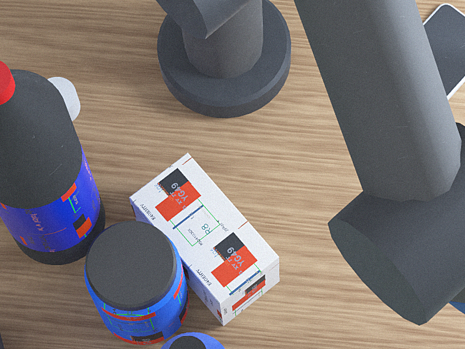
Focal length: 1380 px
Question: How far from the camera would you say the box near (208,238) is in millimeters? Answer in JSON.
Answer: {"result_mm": 1197}

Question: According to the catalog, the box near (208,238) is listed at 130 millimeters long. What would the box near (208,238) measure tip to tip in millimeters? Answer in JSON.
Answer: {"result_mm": 130}

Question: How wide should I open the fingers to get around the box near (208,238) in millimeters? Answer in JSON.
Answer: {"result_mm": 60}

